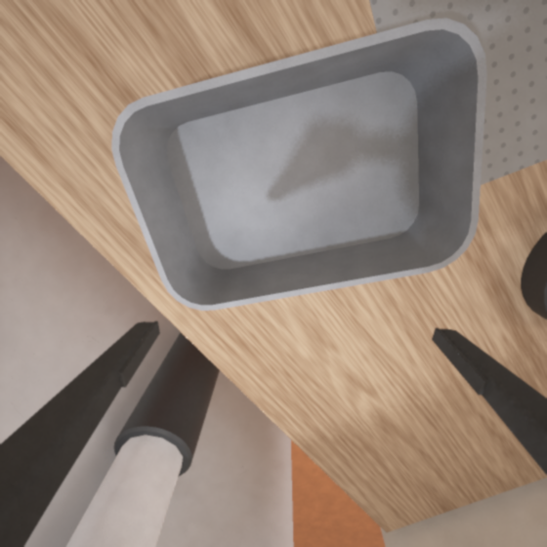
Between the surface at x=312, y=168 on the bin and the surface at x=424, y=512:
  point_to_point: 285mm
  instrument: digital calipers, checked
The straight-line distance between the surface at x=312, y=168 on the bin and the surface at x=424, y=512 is 285mm.
